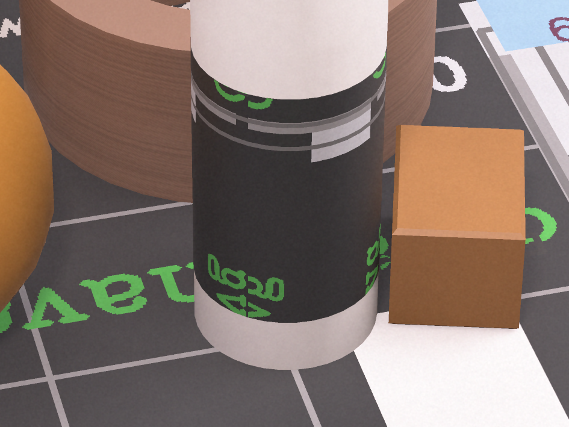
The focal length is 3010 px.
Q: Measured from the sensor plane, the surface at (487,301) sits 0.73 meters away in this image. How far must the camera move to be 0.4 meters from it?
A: 0.33 meters.
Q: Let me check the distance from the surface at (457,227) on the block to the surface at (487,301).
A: 0.022 meters.
